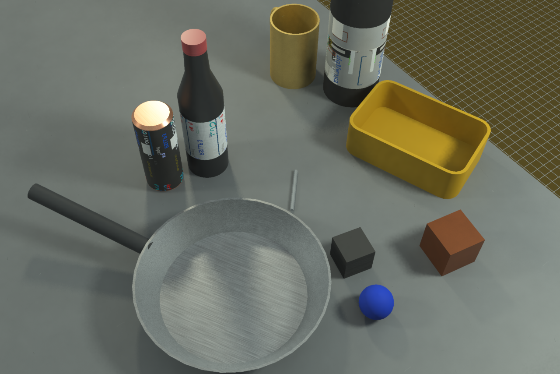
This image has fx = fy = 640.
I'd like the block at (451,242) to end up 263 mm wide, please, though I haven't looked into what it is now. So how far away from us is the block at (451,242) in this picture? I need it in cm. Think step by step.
Actual span ~ 7.1 cm
Endpoints: (429, 258), (473, 225)
Span in the image = sqrt((473 - 429)**2 + (258 - 225)**2) = 55 px
Distance = focal length * actual span / span in the image = 640 * 7.1 / 55 = 82.6 cm
